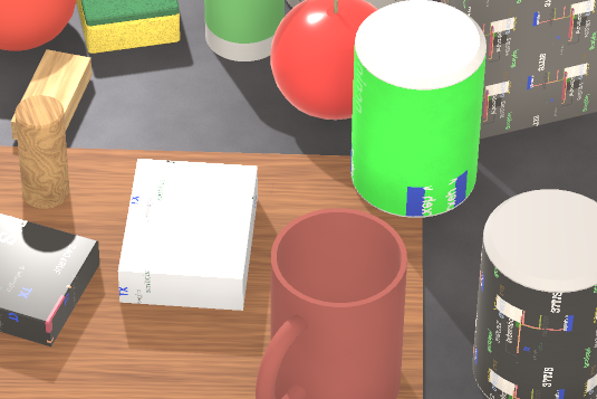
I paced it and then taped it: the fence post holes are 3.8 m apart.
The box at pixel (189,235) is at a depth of 1.5 m.
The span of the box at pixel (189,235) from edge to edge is 0.07 m.
